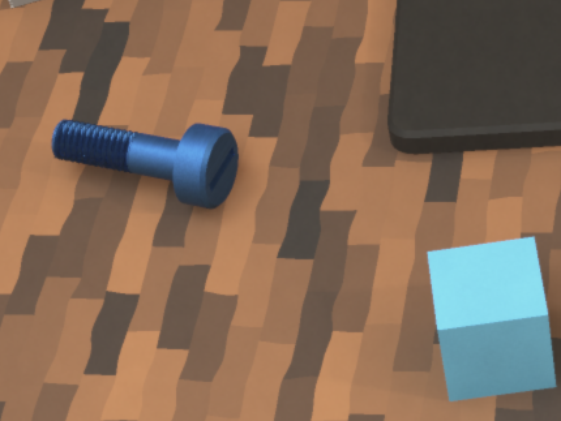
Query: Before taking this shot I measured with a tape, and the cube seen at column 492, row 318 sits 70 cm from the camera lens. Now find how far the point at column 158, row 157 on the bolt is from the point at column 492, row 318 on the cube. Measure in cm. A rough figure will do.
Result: The Euclidean distance from the point at column 492, row 318 on the cube to the point at column 158, row 157 on the bolt measures 16 cm.
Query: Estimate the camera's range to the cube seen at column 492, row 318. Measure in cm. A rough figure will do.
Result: The z-distance from the camera to the cube seen at column 492, row 318 is 70 cm.
